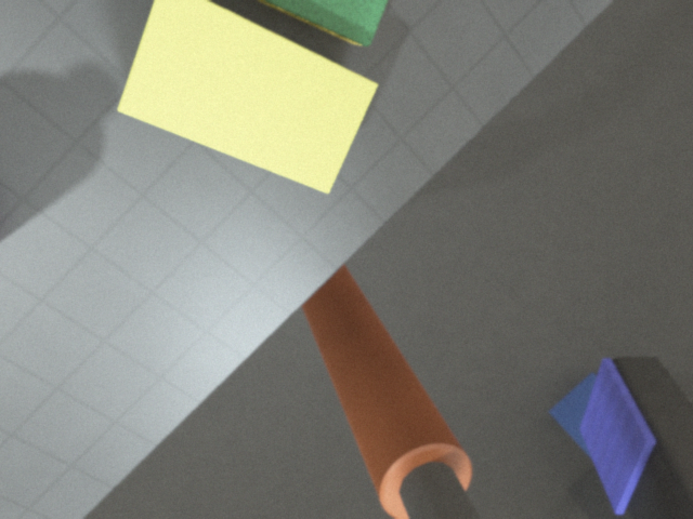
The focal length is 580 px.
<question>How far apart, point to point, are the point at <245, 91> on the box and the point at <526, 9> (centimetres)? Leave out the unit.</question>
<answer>22</answer>
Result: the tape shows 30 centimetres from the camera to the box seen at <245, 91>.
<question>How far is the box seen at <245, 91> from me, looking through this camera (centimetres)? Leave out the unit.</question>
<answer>30</answer>
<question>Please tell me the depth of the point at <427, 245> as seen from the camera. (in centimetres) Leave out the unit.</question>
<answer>135</answer>
